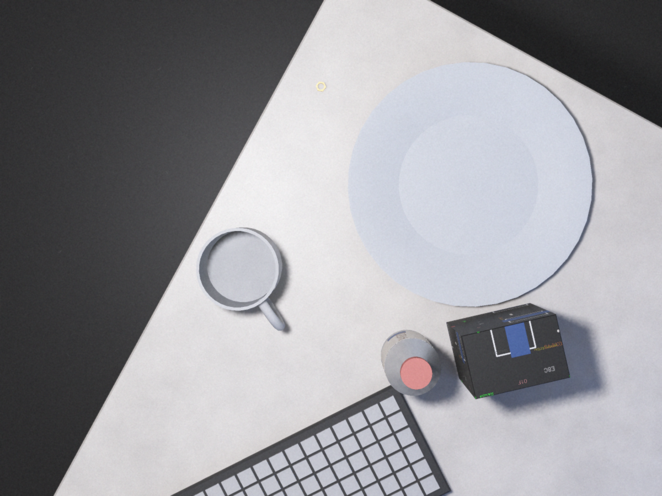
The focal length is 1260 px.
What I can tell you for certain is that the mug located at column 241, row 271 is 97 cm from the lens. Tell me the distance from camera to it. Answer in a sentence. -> The camera is 97 cm from the mug located at column 241, row 271.
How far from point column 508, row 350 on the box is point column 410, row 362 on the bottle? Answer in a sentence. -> I get 6.7 cm.
